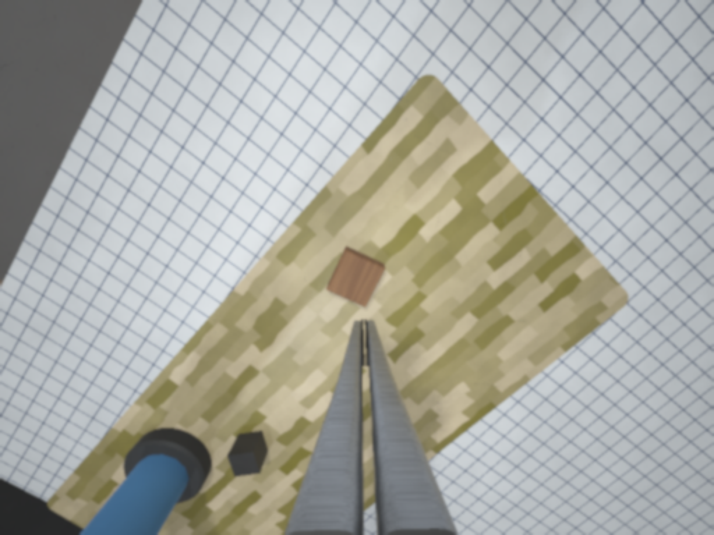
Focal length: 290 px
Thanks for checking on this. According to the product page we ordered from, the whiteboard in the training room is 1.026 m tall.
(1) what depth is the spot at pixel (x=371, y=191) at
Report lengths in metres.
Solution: About 0.259 m
